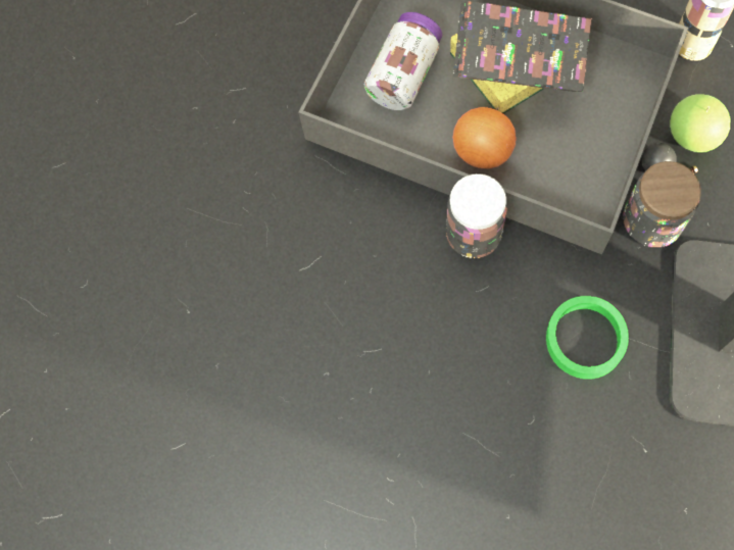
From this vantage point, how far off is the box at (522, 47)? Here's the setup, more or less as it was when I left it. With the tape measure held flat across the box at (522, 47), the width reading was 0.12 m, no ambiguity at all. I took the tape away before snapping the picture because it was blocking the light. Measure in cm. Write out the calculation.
Physical size ≈ 12.0 cm (from the question)
Endpoints: (517, 83), (526, 9)
Size in pixels = √((526 - 517)² + (83 - 9)²) = 75 px
Focal length ≈ 1000 px
Depth = focal length · physical size / size in pixels = 1000 · 12.0 / 75 = 160.0 cm
